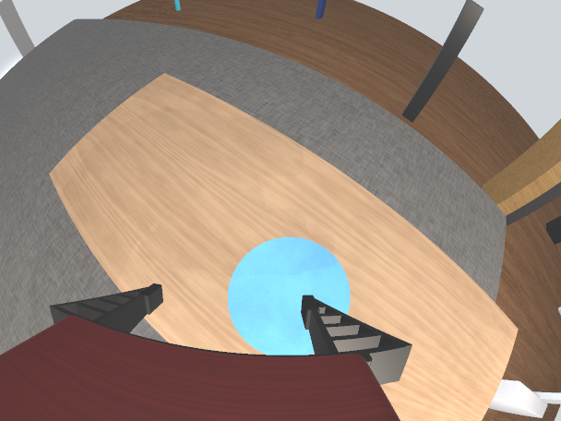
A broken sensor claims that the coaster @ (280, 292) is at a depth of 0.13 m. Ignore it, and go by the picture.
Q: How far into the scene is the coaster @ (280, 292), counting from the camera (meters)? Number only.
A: 0.158
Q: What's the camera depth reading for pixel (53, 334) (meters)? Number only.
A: 0.034
